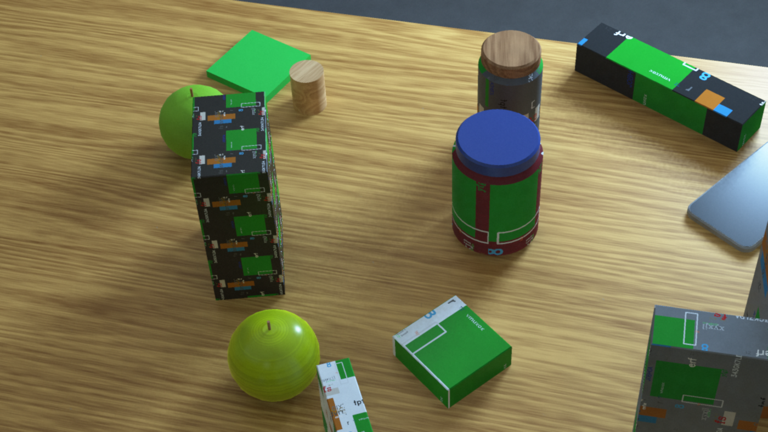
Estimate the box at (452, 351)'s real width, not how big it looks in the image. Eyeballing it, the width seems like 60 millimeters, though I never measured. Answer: approx. 78 millimeters
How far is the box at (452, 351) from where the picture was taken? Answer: approx. 1159 millimeters
